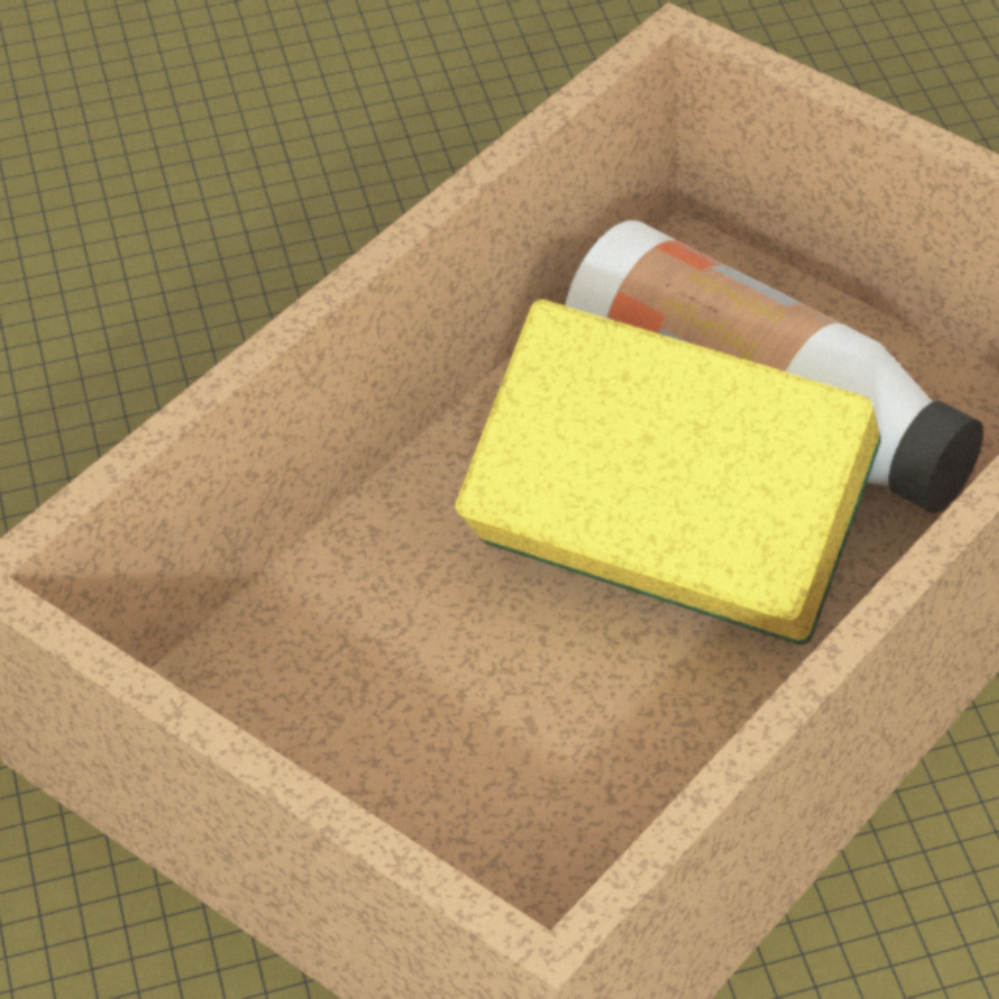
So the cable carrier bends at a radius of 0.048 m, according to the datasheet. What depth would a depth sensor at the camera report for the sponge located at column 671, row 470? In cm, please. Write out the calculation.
True span ≈ 7.0 cm
Opposite edges: (630, 589), (708, 348)
Span in pixels = √((708 − 630)² + (589 − 348)²) = 253 px
Focal length ≈ 2720 px
Distance = focal length × true span / span in pixels = 2720 × 7.0 / 253 = 75.3 cm
